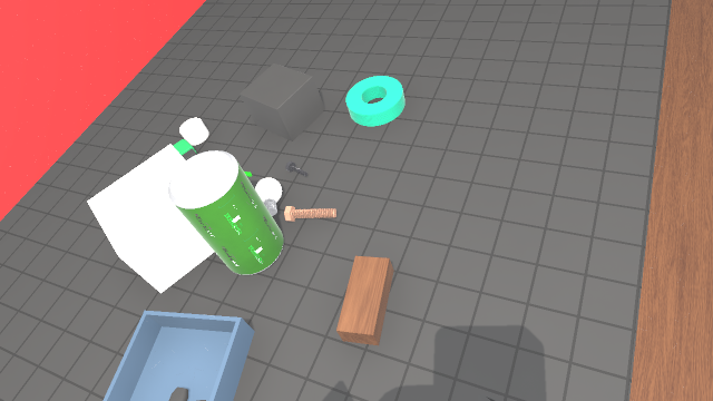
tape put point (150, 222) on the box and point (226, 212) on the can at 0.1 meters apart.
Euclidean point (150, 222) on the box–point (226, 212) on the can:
0.1 meters
